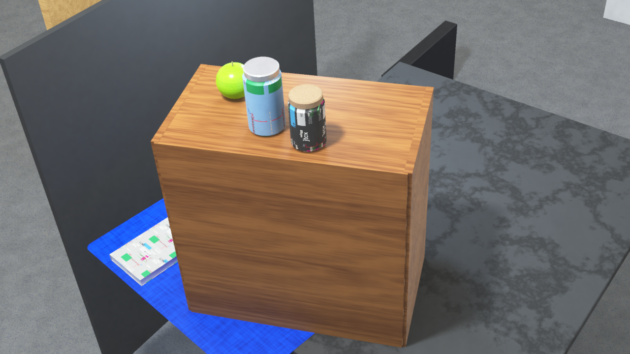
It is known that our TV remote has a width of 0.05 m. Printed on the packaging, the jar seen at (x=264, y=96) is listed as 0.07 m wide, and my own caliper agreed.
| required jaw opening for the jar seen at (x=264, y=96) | 0.07 m |
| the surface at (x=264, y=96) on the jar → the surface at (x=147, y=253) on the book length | 0.69 m |
